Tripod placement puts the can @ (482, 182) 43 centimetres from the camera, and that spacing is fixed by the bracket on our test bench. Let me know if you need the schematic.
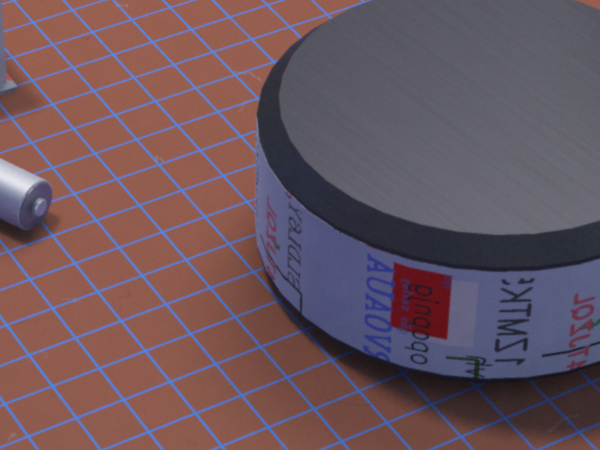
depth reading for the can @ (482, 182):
43 centimetres.
